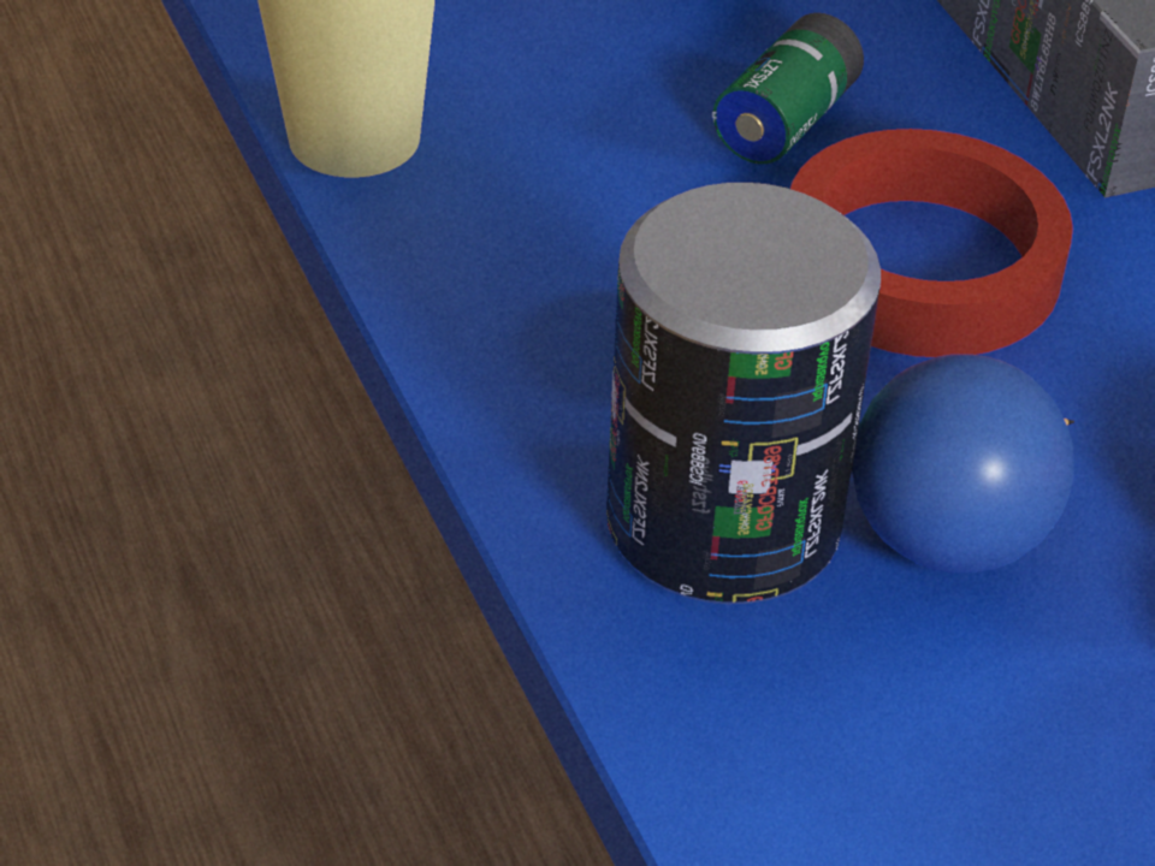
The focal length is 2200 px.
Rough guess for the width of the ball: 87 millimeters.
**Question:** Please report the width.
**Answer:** 64 millimeters

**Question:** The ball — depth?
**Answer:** 637 millimeters

